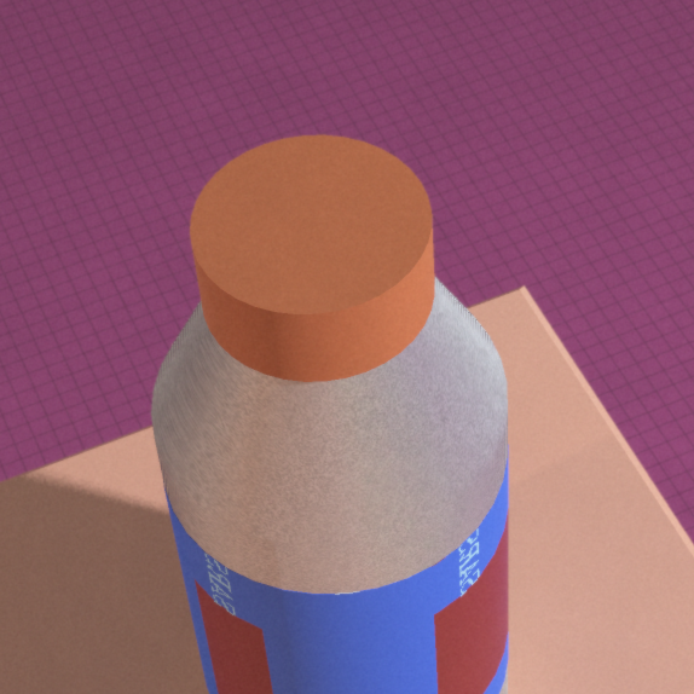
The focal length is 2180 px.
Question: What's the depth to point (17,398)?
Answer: 137.8 cm

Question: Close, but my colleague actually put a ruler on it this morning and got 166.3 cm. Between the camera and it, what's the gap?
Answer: 166.3 cm

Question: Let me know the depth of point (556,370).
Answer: 48.4 cm

